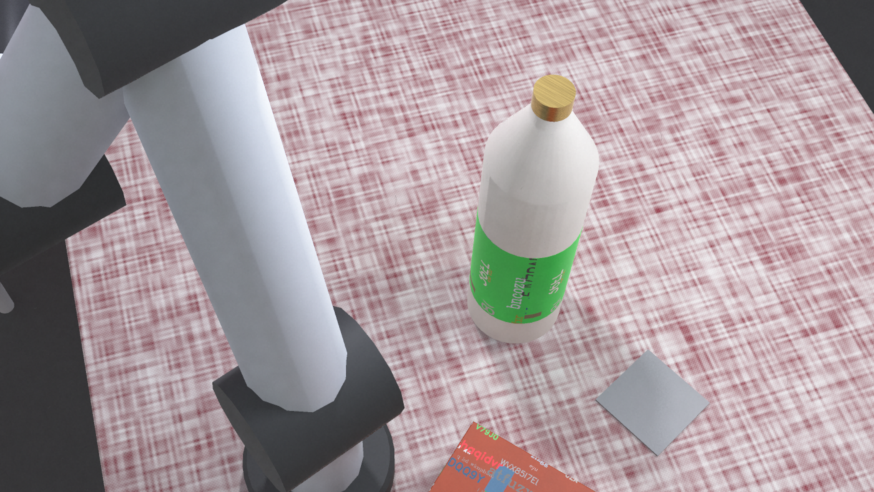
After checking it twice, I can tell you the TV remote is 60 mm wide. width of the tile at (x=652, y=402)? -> ~72 mm
